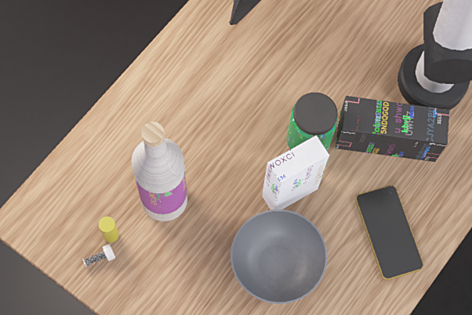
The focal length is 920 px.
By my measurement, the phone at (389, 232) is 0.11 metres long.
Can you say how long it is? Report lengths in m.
0.11 metres.
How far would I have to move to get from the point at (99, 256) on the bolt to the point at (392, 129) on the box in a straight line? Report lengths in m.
About 0.37 metres.
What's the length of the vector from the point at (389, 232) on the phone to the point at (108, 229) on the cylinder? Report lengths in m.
About 0.33 metres.
